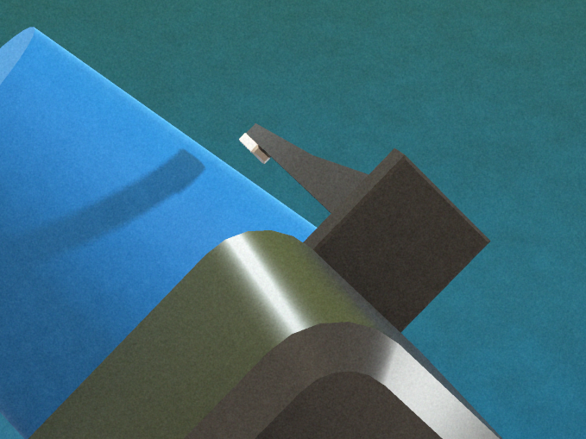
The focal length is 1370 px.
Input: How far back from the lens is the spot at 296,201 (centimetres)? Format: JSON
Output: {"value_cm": 222.4}
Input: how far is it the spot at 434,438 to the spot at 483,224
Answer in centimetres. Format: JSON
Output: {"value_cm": 206.3}
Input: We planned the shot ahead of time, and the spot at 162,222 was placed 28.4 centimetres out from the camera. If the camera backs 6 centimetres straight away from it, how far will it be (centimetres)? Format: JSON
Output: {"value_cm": 34.4}
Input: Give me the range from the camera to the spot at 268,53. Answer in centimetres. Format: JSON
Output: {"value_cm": 255.1}
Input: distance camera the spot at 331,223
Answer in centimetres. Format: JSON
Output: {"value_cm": 20.6}
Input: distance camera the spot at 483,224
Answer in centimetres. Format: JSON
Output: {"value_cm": 220.4}
